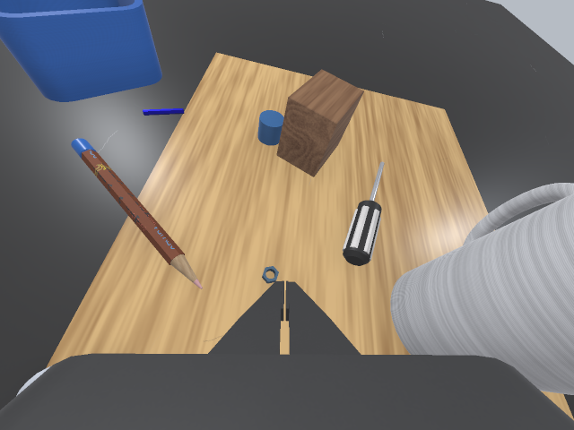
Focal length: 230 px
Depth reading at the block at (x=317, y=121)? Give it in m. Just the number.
0.165

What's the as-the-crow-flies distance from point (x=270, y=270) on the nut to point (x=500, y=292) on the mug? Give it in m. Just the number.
0.115

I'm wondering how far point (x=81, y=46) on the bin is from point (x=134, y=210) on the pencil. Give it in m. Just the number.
0.143

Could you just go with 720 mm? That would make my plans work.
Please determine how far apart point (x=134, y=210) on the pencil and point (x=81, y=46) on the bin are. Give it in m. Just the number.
0.143

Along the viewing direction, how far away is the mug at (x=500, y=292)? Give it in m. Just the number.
0.092

